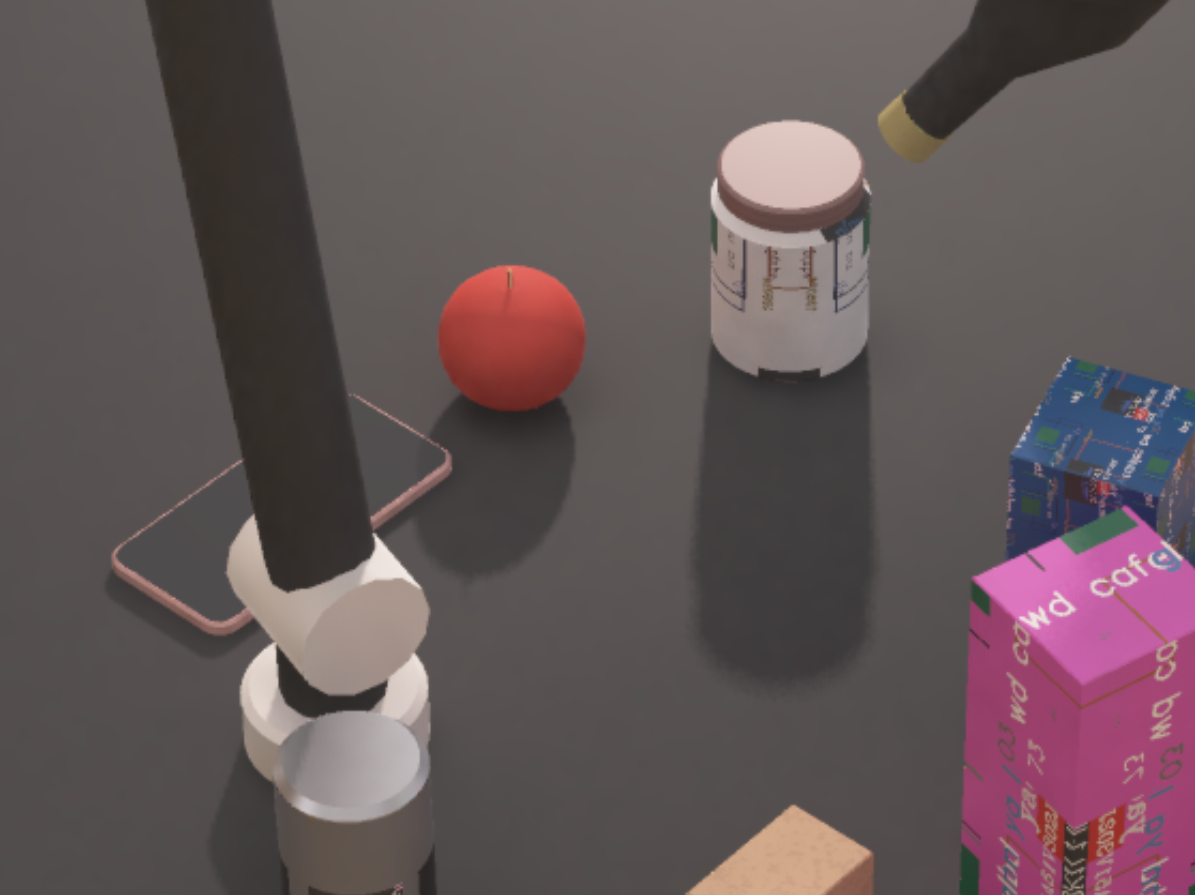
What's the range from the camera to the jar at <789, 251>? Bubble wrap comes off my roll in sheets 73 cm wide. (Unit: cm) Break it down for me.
True span ≈ 7.5 cm
Edge pixels: (712, 251), (868, 251)
Span in pixels = 868 - 712 = 156 px
Focal length ≈ 5620 px
Distance = focal length * true span / span in pixels = 5620 * 7.5 / 156 = 270.2 cm
